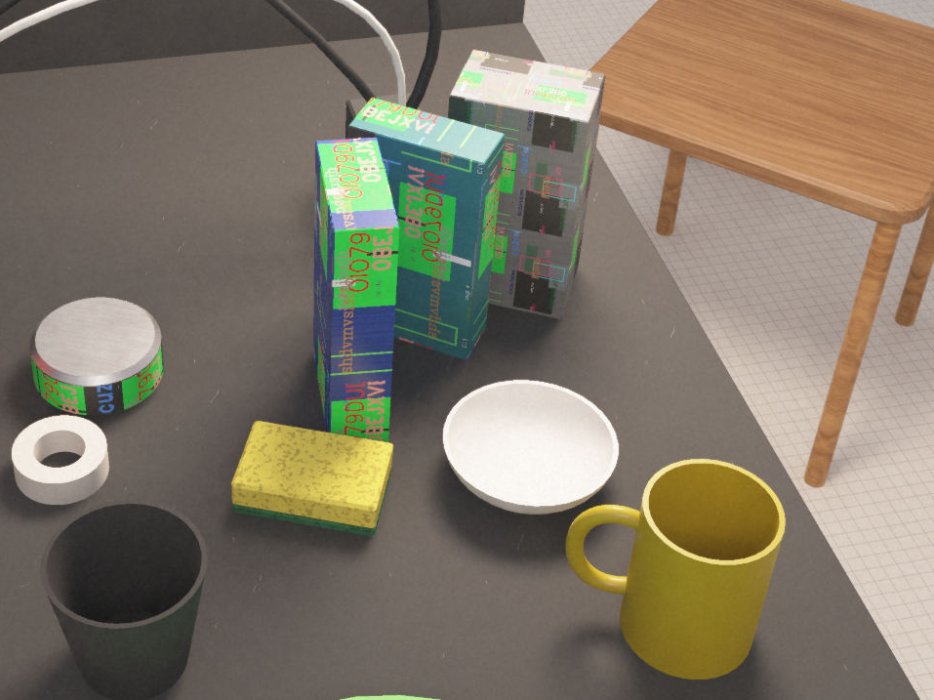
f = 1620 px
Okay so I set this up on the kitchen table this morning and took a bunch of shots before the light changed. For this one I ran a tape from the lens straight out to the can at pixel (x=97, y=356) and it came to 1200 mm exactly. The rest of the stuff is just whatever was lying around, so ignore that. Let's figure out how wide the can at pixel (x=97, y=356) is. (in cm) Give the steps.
Distance from the camera ≈ 120.0 cm (given)
Edges: (31, 361), (162, 352)
Size in the image = √((162 − 31)² + (361 − 352)²) = 131 px
Physical size = distance from the camera × size in the image ÷ focal length = 120.0 × 131 ÷ 1620 = 9.7 cm
